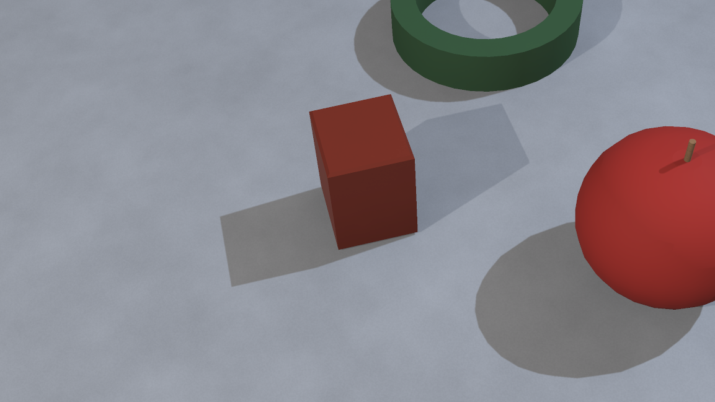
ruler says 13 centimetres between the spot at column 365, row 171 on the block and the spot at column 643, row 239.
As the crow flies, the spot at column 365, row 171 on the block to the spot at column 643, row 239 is 13 centimetres.
